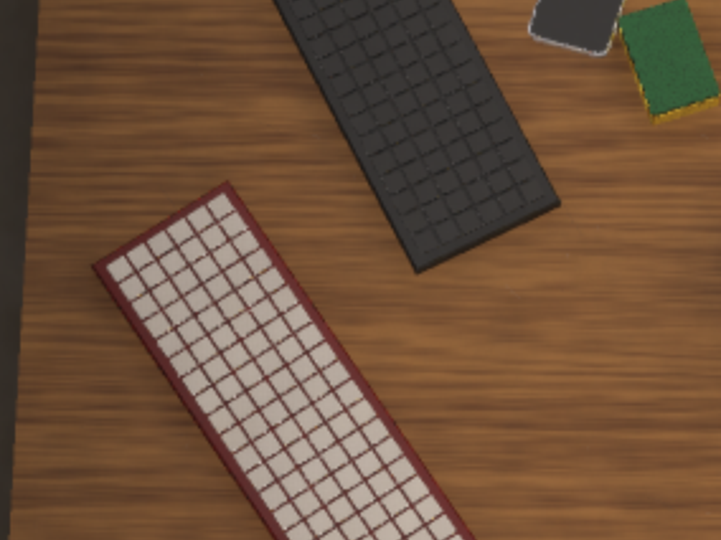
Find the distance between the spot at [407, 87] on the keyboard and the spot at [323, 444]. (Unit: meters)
roughly 0.31 metres

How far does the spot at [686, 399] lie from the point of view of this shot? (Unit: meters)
roughly 3.09 metres

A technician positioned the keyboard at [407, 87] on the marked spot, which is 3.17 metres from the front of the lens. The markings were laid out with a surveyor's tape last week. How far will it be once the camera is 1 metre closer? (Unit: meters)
2.17 metres

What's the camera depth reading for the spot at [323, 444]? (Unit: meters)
roughly 3.07 metres

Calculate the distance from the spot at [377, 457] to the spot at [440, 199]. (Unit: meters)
roughly 0.22 metres

